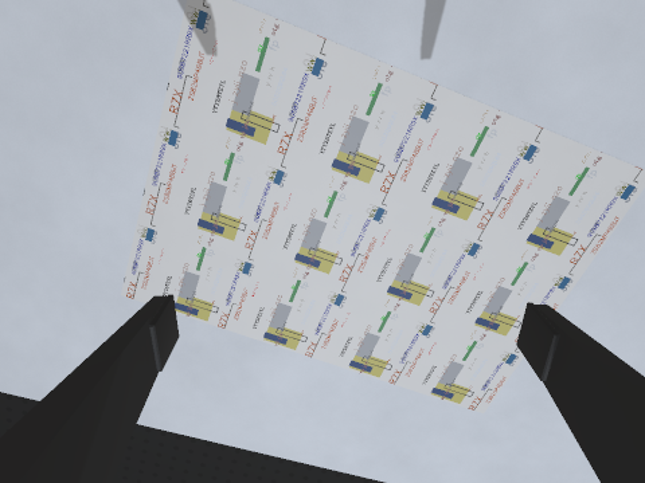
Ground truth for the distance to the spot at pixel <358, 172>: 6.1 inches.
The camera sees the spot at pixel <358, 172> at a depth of 6.1 inches.
